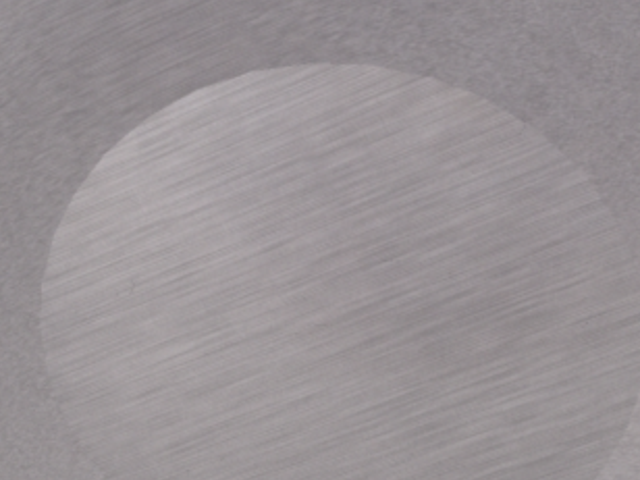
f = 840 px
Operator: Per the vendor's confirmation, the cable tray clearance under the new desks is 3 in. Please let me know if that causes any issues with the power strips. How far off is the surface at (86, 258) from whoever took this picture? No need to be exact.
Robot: 8 in
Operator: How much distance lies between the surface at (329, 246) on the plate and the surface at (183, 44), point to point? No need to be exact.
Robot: 2 in
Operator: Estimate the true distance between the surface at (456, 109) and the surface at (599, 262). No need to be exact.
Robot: 2 in
